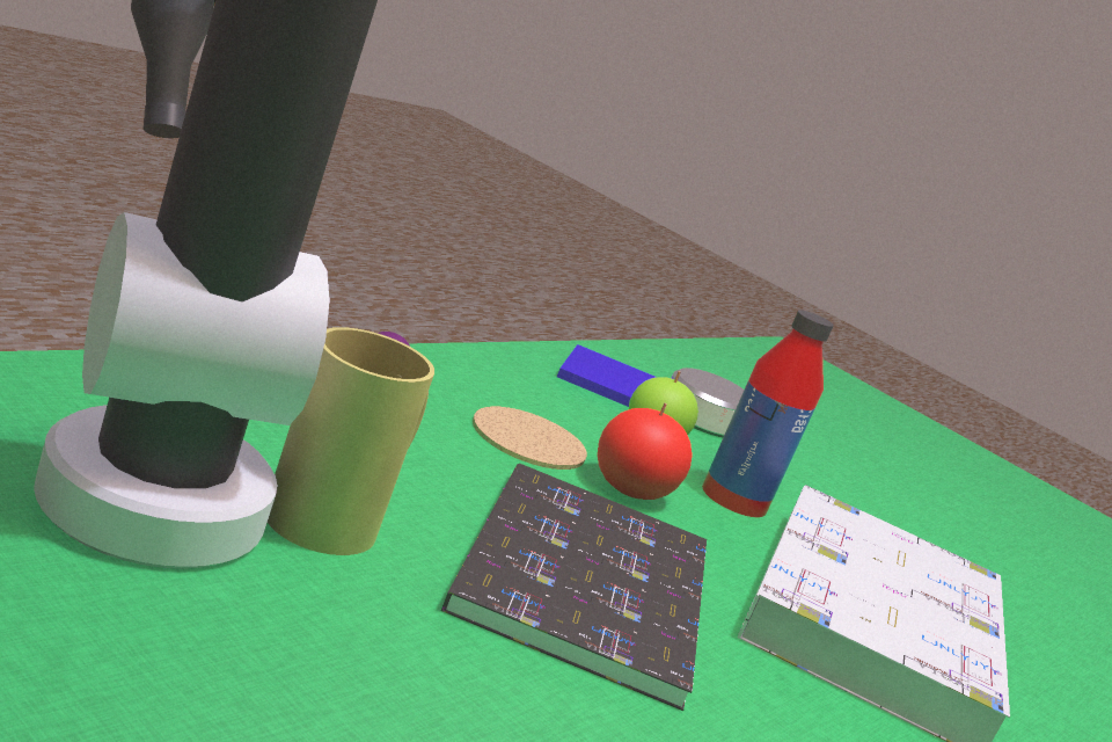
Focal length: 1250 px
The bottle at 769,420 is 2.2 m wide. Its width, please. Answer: Roughly 2.2 inches. The 2.2 m figure must have the wrong number or unit.
